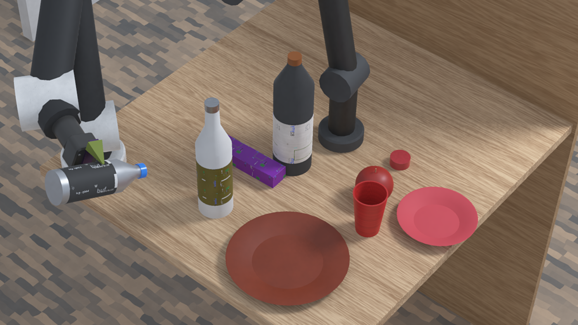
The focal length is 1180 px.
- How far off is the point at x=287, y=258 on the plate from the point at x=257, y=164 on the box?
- roughly 0.26 metres
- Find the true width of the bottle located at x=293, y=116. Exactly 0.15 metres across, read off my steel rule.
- 0.15 metres wide.
